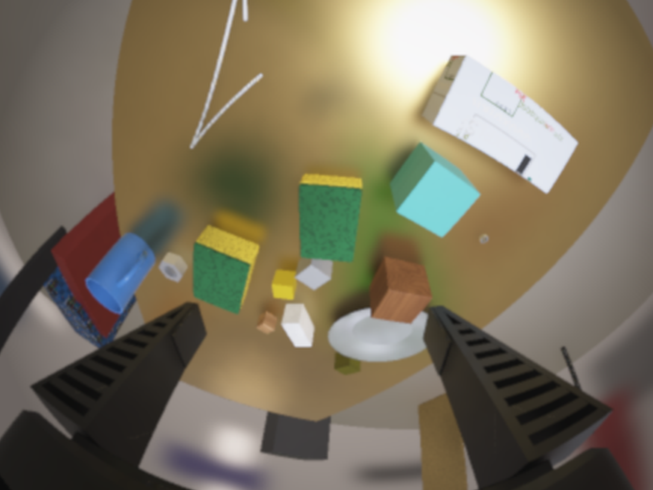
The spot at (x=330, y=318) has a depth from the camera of 0.403 m.
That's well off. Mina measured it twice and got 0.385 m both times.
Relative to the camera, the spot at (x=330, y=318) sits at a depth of 0.385 m.
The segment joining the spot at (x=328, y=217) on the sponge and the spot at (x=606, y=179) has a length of 0.367 m.
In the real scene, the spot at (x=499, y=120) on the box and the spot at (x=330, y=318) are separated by 0.337 m, point to point.
